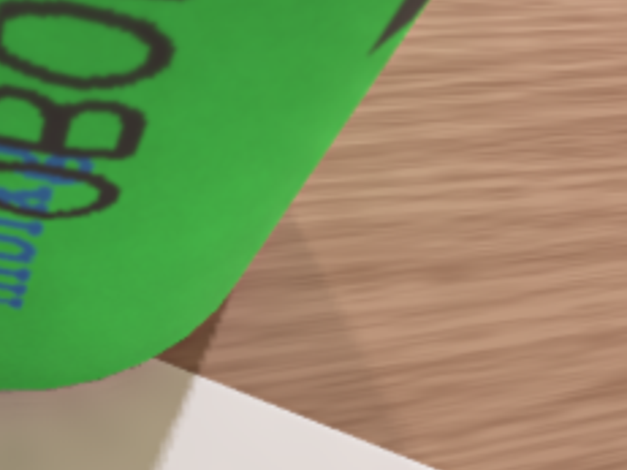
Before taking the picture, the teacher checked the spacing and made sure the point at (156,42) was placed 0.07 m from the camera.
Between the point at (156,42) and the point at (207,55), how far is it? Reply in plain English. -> I get 0.004 m.
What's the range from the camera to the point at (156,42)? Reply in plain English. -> The answer is 0.07 m.
